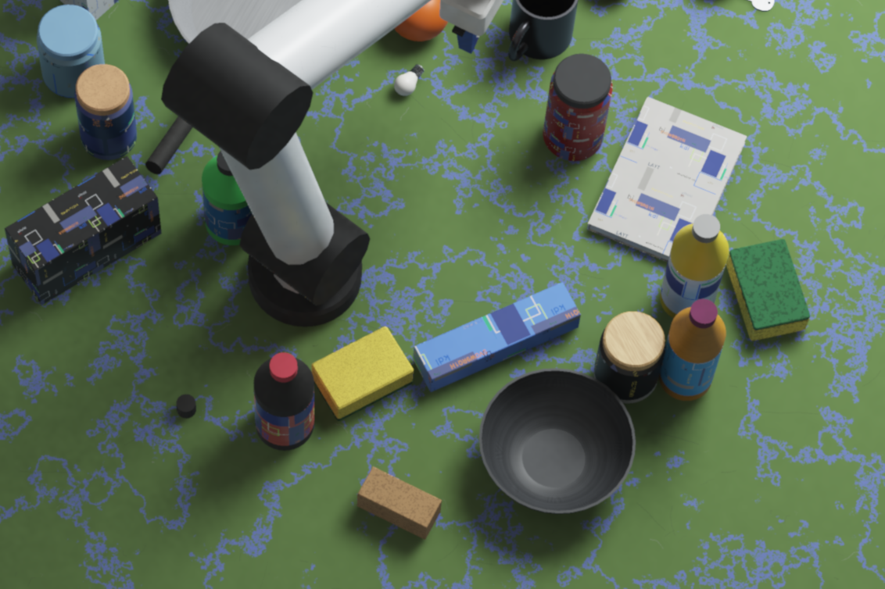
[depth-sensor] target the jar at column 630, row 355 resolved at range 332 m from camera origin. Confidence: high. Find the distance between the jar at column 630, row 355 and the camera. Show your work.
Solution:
332 m can't be right, so I'll go by the picture.
Actual size ≈ 7.3 cm
Endpoints: (598, 349), (661, 365)
Size in the image = √((661 − 598)² + (365 − 349)²) = 65 px
Focal length ≈ 2950 px
Depth = focal length × actual size / size in the image = 2950 × 7.3 / 65 = 331.3 cm
